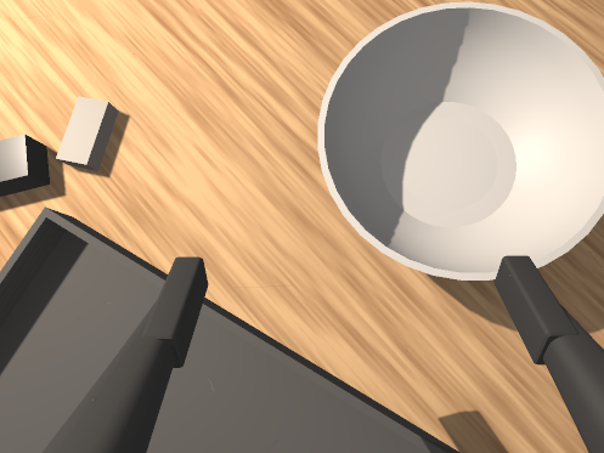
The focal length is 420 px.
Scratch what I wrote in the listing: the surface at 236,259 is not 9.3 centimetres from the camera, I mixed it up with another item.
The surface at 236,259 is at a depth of 21.9 centimetres.
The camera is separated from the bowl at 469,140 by 21.2 centimetres.
